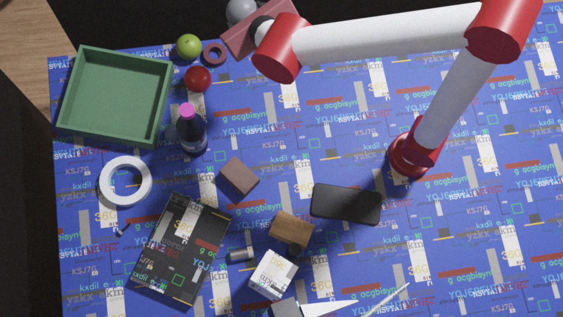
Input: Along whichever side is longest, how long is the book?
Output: approx. 20.8 cm
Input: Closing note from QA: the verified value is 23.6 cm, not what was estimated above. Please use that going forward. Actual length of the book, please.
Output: 23.6 cm
